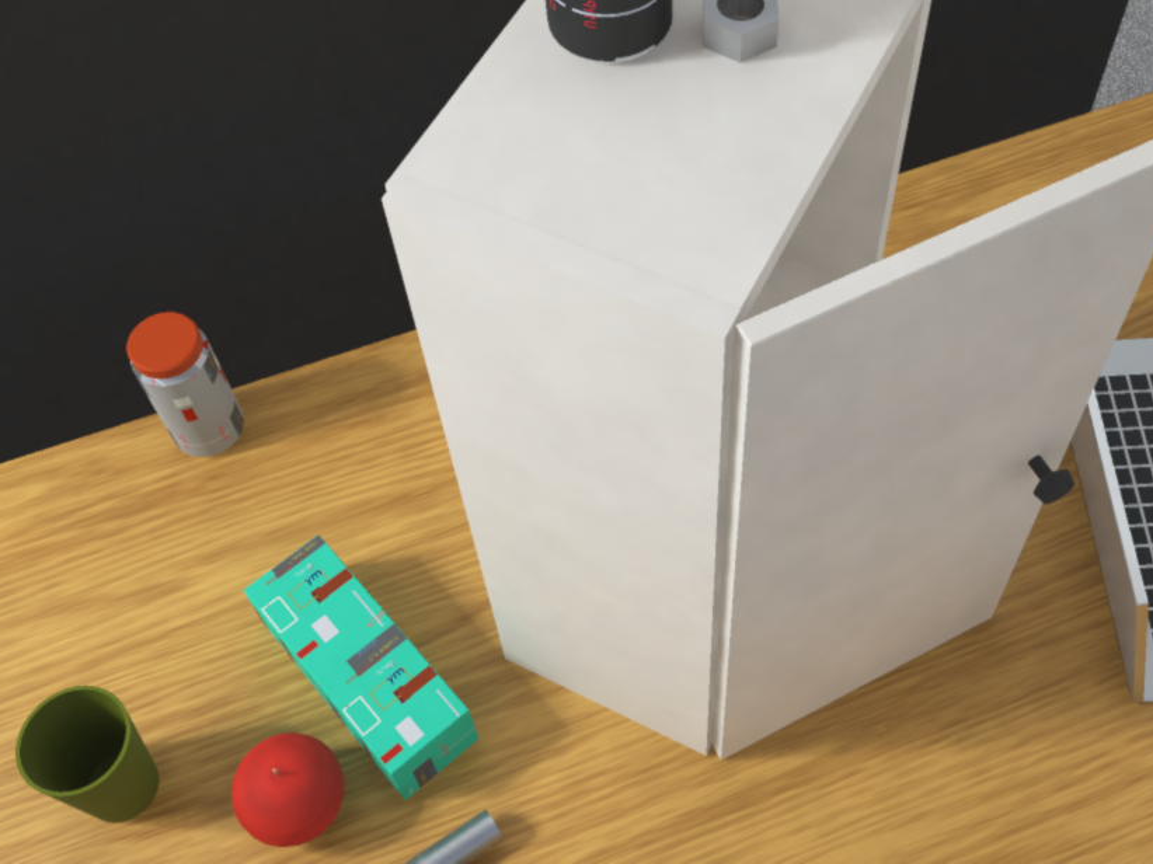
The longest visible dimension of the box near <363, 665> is 21cm.
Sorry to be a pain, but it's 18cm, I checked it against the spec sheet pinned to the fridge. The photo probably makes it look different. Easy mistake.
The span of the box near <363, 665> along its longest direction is 18cm.
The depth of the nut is 67cm.
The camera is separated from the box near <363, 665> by 99cm.
